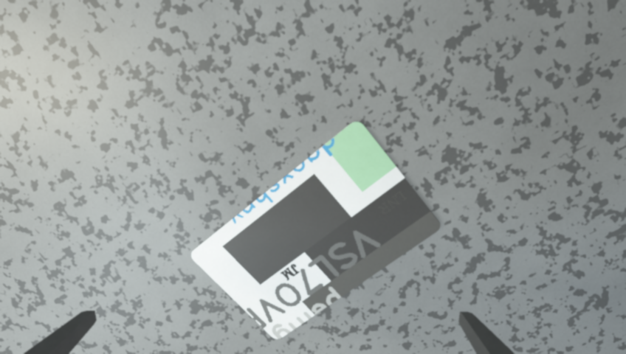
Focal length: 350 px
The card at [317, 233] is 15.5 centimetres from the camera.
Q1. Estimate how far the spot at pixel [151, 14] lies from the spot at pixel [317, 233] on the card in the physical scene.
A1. ~11 centimetres.

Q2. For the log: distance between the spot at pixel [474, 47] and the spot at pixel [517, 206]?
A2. ~6.9 centimetres.

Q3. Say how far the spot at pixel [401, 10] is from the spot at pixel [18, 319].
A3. ~22.7 centimetres.

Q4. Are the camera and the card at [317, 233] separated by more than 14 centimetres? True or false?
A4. True.

